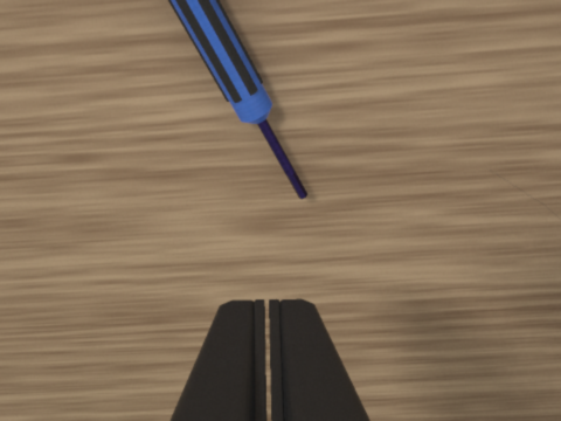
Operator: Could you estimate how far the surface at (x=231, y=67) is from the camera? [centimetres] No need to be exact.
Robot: 19 centimetres
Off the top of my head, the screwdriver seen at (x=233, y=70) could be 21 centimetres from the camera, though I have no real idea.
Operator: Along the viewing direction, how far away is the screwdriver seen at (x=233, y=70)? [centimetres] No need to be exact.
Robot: 19 centimetres
